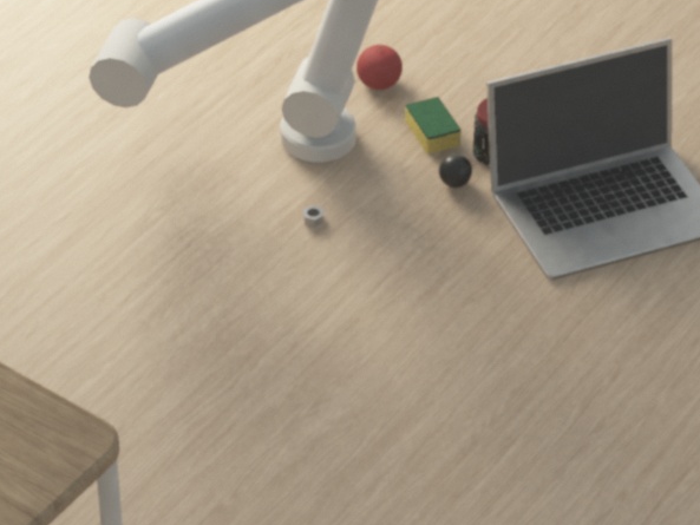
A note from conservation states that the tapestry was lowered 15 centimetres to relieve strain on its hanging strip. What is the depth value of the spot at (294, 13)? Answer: 443 centimetres.
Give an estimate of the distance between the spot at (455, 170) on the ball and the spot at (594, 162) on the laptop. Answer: Around 25 centimetres.
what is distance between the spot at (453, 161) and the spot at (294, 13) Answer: That's roughly 55 centimetres.
